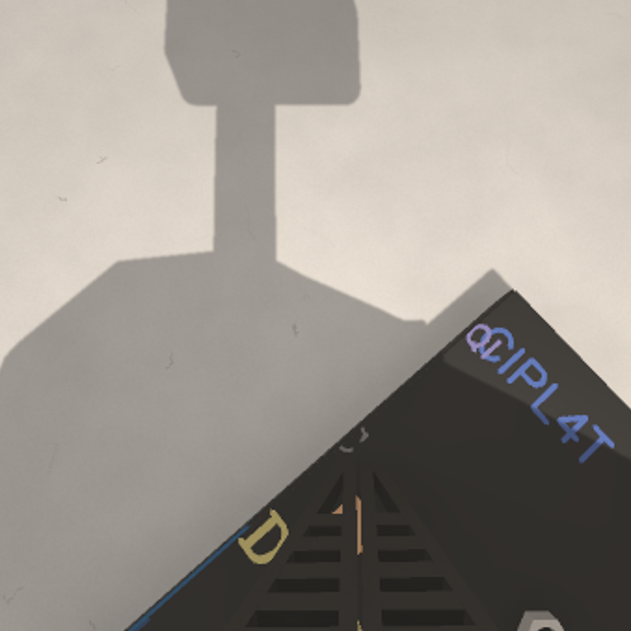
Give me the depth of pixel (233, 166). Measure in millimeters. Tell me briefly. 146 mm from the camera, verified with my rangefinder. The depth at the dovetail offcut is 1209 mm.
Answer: 146 mm.
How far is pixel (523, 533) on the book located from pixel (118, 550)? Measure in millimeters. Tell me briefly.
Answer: It comes to 101 mm.
